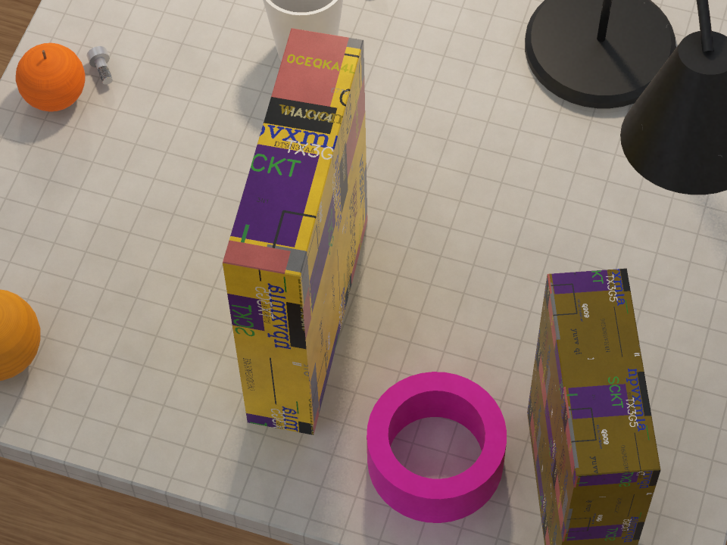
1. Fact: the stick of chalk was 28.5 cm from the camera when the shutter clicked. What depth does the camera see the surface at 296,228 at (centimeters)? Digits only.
129
